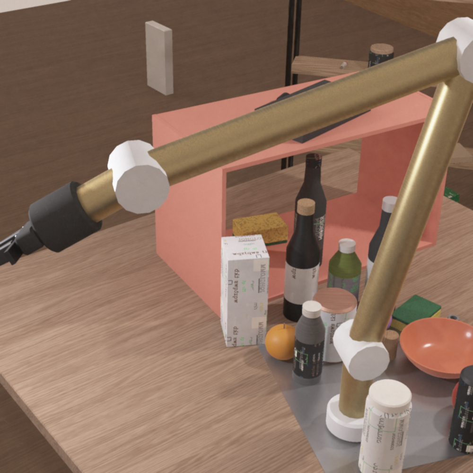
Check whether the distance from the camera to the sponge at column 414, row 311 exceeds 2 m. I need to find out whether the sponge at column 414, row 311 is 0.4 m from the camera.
No

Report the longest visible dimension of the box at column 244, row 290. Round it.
0.2 m

